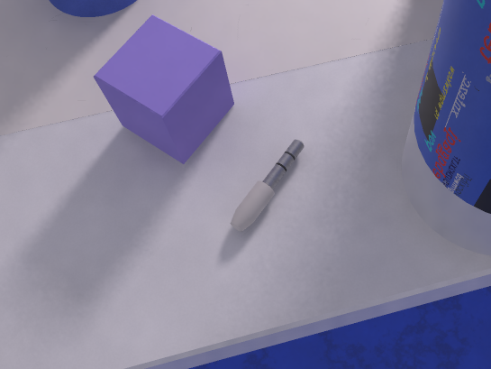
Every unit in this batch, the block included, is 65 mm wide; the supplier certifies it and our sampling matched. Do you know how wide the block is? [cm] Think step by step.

Real size = 6.5 cm (your figure)
Answer: 6.5 cm
